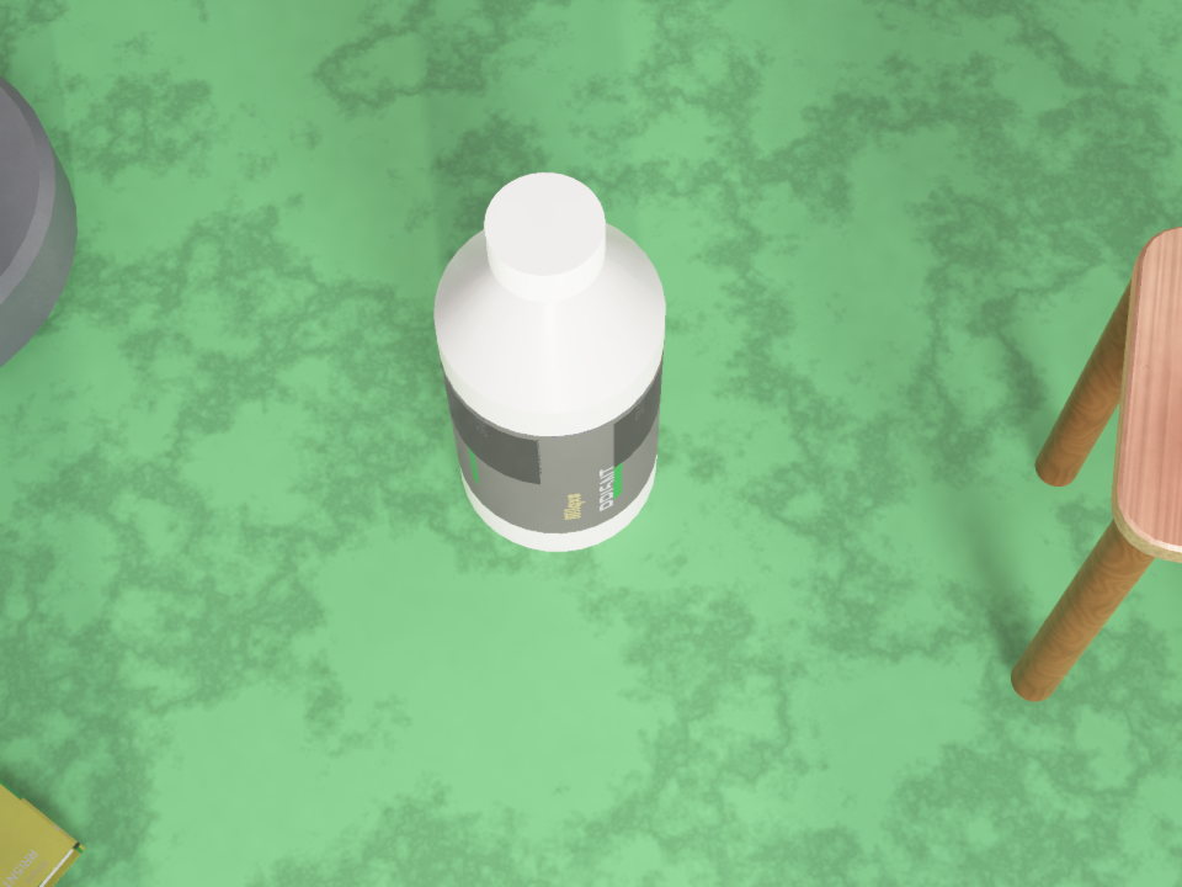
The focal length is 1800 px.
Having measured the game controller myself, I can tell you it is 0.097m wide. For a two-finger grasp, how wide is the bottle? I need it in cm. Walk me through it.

Distance ≈ 48.4 cm
Endpoints: (441, 362), (661, 362)
Size in the image = 661 - 441 = 220 px
Actual size = distance * size in the image / focal length = 48.4 * 220 / 1800 = 5.9 cm
